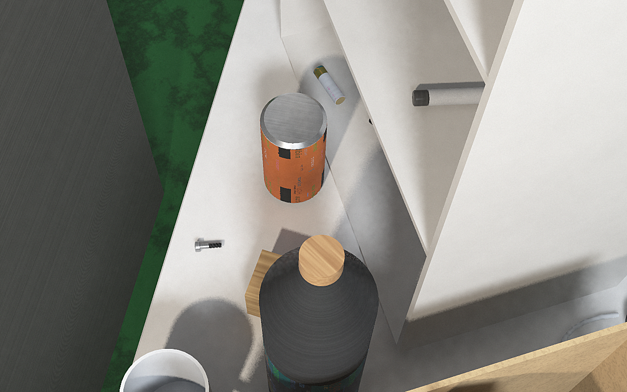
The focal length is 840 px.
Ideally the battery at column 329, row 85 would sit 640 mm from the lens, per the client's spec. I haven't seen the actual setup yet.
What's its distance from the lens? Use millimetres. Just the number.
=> 961
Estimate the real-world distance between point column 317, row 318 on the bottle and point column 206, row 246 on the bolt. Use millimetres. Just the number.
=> 327
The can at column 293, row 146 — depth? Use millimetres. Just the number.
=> 806
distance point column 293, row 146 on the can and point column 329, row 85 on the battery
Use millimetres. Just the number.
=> 178
